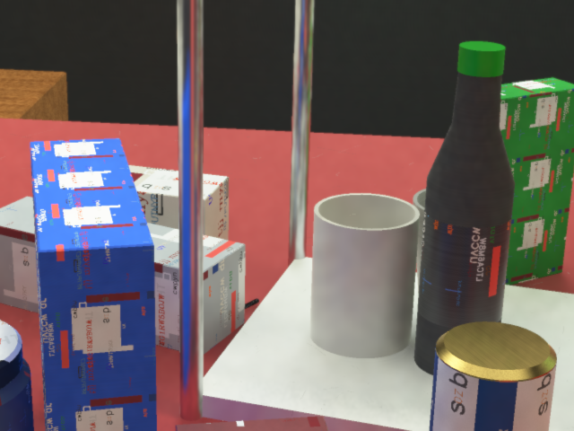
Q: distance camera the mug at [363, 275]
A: That's 32.3 in.
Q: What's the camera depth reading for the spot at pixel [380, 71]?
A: The spot at pixel [380, 71] sits about 138 in away.
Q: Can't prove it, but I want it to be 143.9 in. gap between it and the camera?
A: The spot at pixel [380, 71] sits about 138 in away.
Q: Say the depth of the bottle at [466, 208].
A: Its depth is about 30.4 in.
